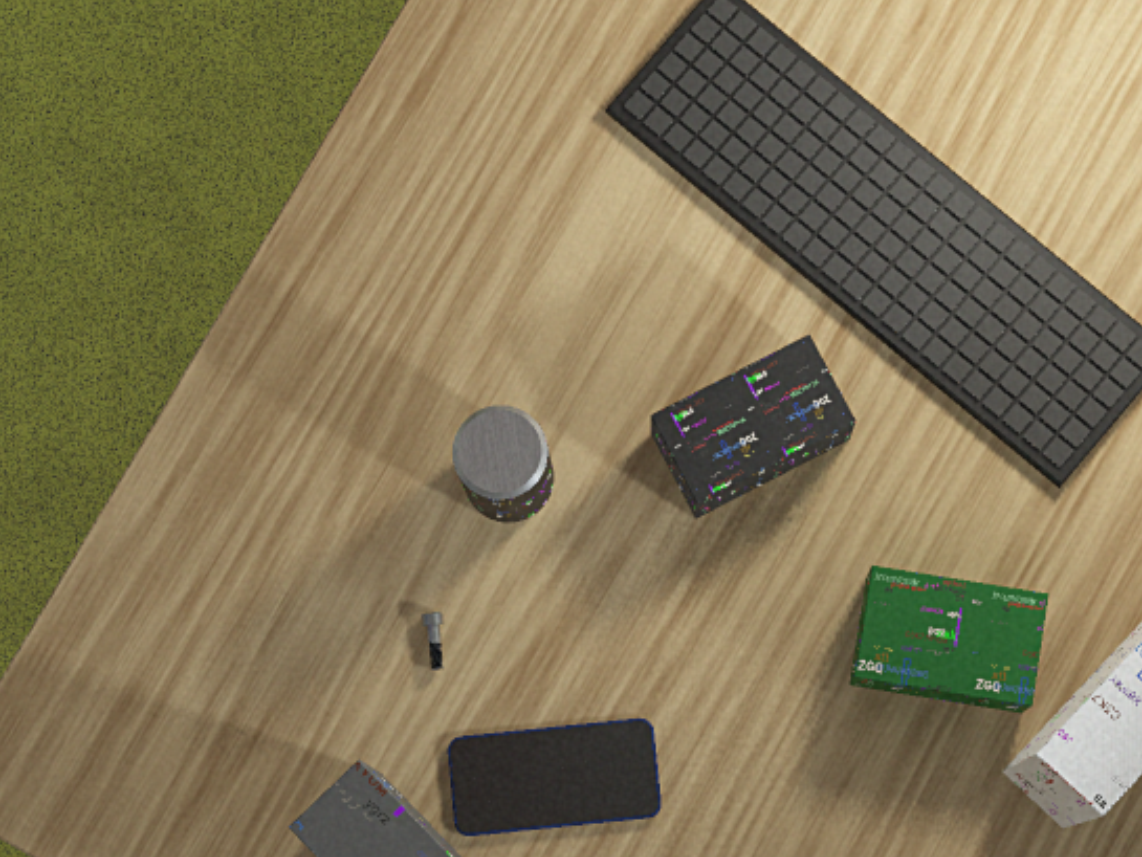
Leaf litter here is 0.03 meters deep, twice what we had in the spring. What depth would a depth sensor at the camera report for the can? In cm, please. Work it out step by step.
Real size ≈ 6.5 cm
Edge pixels: (459, 478), (548, 448)
Size in the image = √((548 − 459)² + (478 − 448)²) = 94 px
Focal length ≈ 2960 px
Distance = focal length × real size ÷ size in the image = 2960 × 6.5 ÷ 94 = 204.7 cm
